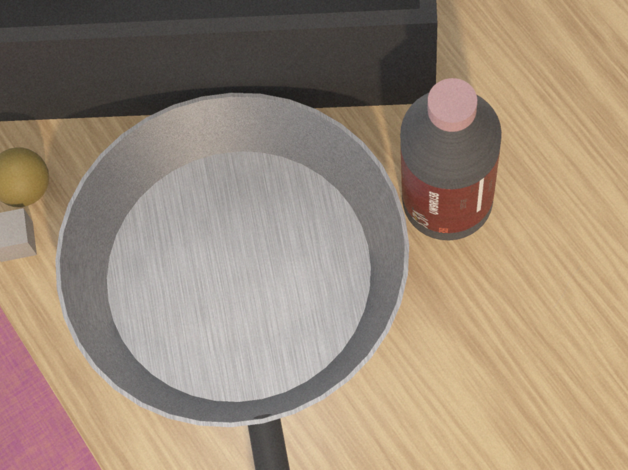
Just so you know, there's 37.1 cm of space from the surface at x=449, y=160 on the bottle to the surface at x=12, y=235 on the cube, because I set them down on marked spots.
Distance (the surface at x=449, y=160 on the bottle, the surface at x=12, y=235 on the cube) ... 37.1 cm
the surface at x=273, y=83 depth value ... 119.1 cm
